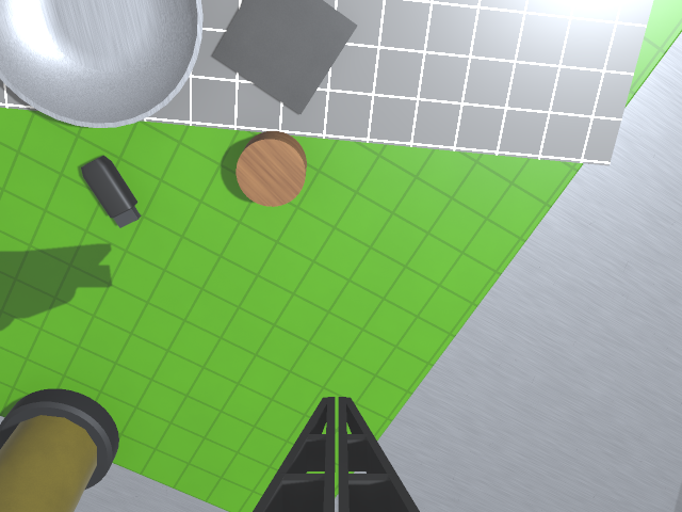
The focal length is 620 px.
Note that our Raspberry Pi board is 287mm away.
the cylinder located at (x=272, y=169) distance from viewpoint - 396mm.
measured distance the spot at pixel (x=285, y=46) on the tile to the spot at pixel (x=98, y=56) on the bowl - 118mm.
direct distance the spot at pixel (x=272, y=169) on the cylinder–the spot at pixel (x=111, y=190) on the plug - 111mm.
